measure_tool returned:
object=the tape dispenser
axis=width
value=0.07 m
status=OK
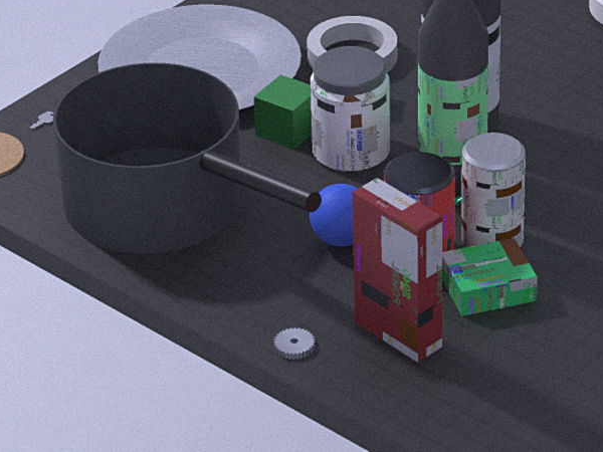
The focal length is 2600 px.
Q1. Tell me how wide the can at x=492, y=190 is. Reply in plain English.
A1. Something like 0.06 m.

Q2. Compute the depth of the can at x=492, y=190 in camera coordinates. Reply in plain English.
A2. I'd estimate 2.71 m.

